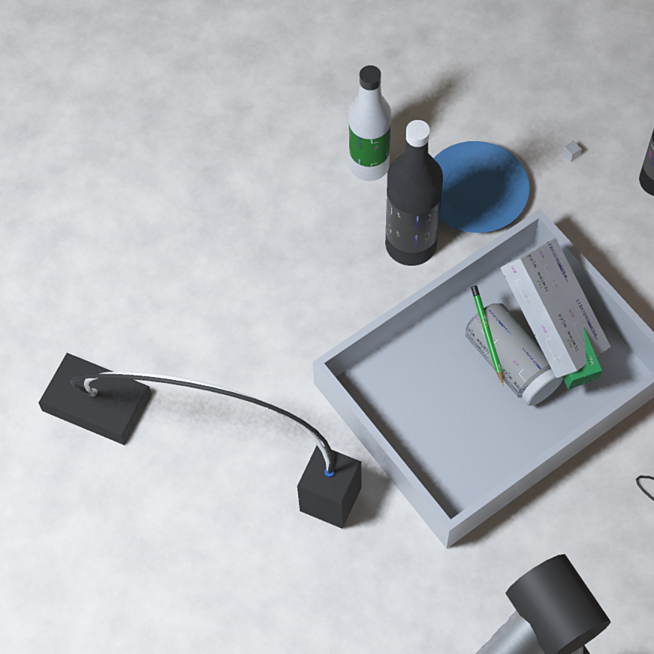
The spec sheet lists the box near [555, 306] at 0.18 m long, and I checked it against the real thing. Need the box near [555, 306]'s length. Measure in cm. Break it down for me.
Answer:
Physical size = 18.0 cm (as stated)
There's nothing to calculate: the length is 18.0 cm.
